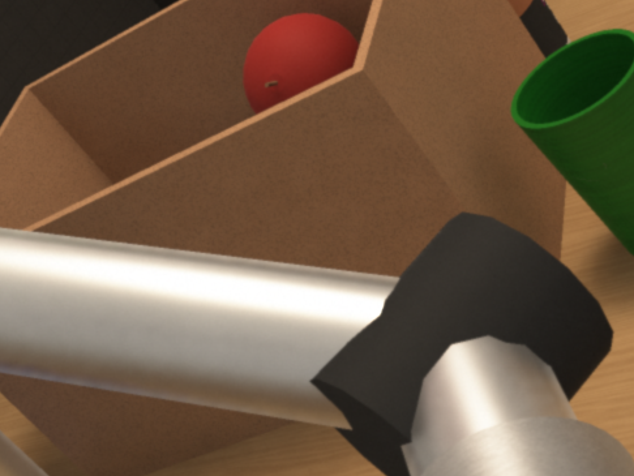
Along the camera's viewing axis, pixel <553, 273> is 0.433 m out.
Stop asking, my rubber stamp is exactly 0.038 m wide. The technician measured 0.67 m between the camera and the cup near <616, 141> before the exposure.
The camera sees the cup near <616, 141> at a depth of 0.67 m.
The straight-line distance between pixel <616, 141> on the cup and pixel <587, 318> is 0.219 m.
